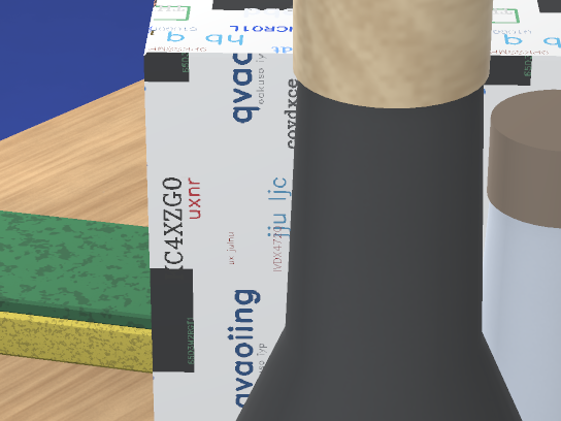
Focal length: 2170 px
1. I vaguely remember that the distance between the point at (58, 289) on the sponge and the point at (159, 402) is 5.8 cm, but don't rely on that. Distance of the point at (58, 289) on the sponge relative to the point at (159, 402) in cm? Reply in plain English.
I get 22.6 cm.
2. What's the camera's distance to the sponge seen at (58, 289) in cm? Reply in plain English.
It's roughly 79.6 cm from the lens.
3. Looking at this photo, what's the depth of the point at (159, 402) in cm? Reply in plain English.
The depth is 57.6 cm.
